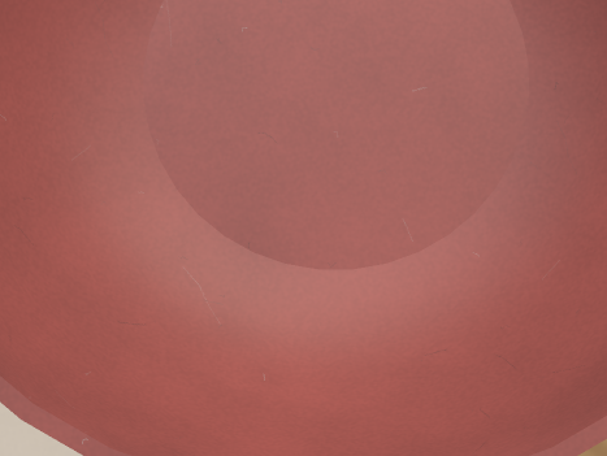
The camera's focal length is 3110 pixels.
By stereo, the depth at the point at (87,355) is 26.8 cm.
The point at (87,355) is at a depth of 26.8 cm.
